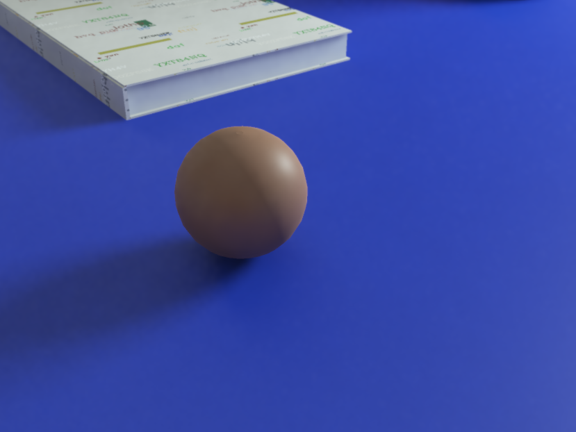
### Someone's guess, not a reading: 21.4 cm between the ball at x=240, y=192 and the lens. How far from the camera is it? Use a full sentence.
The depth at the ball at x=240, y=192 is 19.5 cm.

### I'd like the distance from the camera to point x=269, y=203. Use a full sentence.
The distance between the lens and point x=269, y=203 is 19.8 cm.

